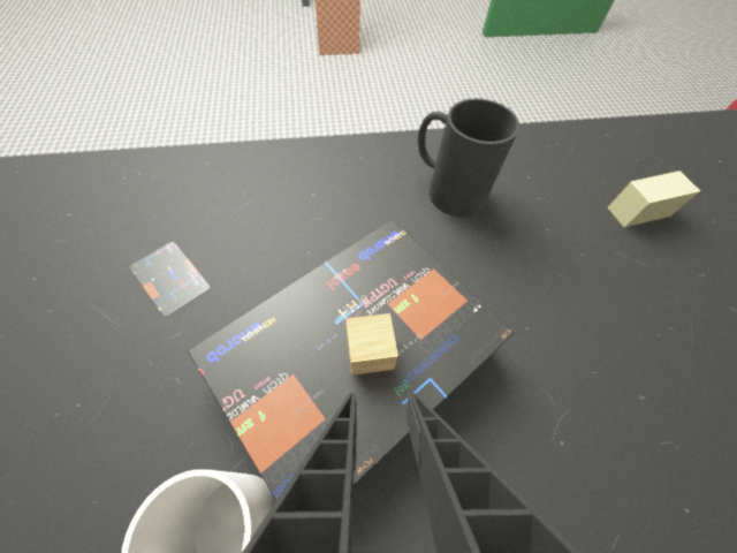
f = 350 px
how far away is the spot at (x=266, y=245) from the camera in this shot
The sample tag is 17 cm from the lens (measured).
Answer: 42.7 cm.
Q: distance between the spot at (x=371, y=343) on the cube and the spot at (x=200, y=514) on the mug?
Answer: 19.7 cm.
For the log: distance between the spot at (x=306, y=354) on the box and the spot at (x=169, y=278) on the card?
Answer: 20.7 cm.
